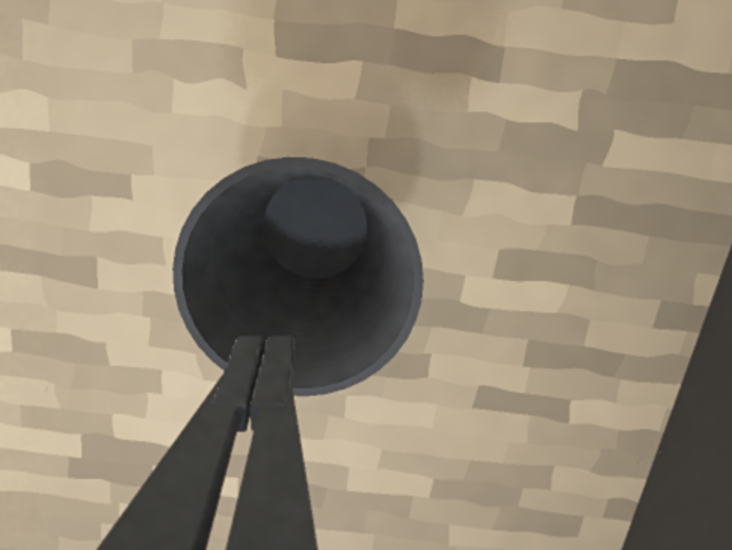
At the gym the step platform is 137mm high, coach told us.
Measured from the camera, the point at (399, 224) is 153mm away.
